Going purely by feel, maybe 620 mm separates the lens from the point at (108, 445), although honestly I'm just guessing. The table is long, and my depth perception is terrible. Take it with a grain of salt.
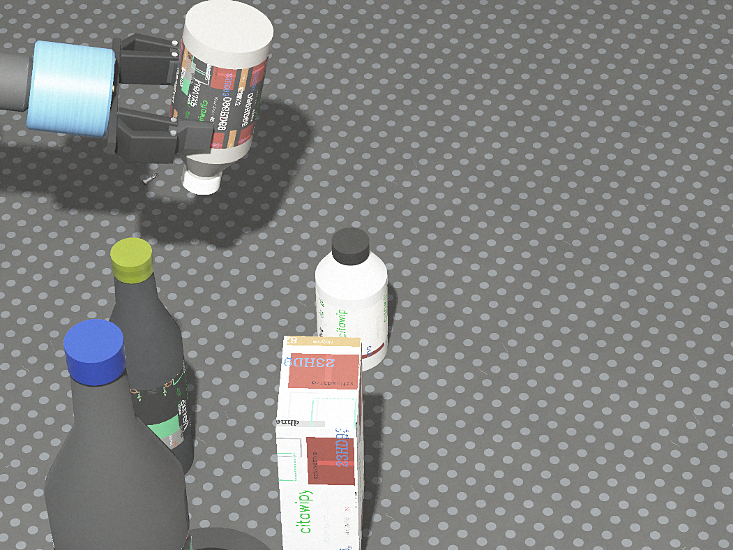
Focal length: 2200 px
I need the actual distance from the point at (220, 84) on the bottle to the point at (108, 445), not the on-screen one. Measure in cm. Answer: 52.1 centimeters.
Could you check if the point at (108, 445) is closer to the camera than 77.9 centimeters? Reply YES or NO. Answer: NO.
